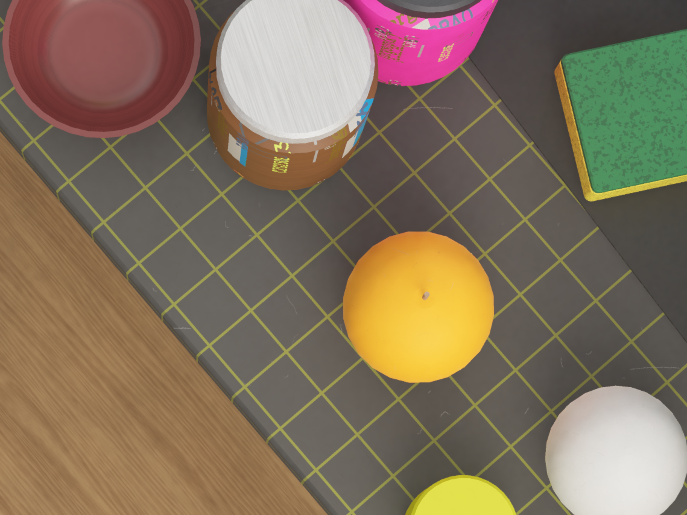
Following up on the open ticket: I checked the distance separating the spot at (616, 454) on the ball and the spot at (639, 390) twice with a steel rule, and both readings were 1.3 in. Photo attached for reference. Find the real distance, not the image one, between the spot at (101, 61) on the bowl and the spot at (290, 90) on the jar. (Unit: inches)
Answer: around 4.4 in
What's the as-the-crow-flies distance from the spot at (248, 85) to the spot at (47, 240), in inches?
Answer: around 23 in
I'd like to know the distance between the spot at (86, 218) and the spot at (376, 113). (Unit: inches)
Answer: around 4.4 in
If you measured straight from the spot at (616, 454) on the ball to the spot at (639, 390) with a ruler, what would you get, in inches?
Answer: 1.3 in
